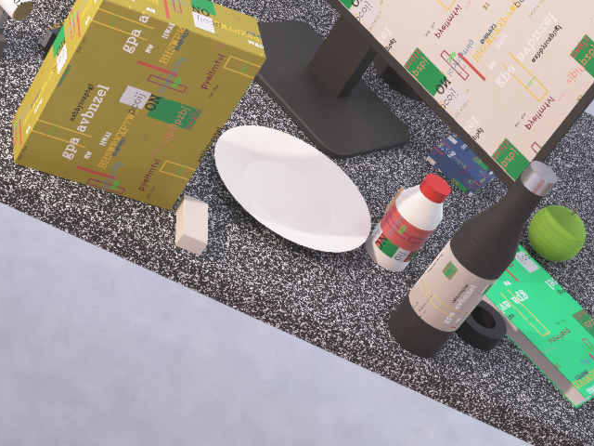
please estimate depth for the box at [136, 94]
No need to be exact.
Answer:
1.4 m.
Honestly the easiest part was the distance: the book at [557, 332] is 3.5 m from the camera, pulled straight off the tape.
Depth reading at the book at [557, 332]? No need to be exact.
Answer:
3.5 m.
